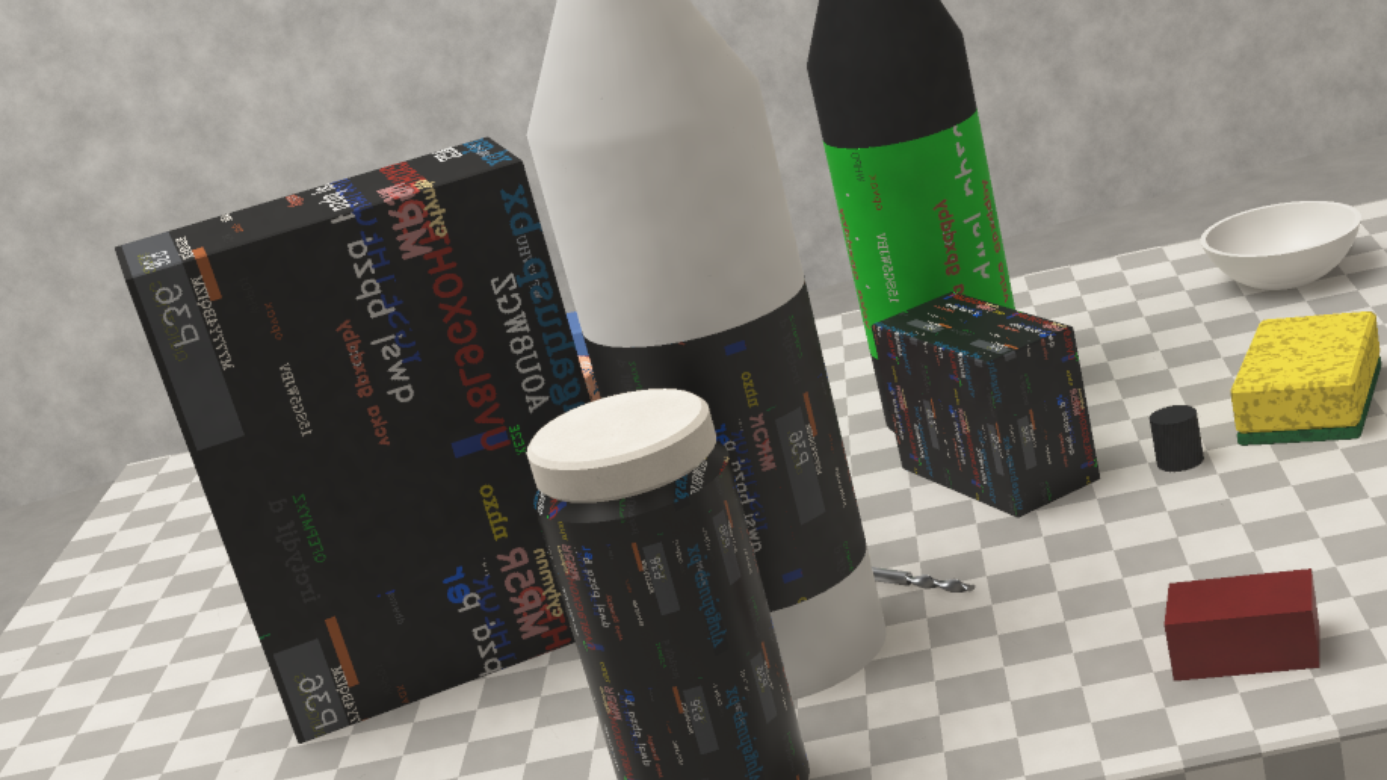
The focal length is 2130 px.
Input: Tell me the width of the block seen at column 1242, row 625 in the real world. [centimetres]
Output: 3.8 centimetres
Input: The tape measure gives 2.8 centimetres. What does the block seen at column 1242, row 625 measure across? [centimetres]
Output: 2.8 centimetres
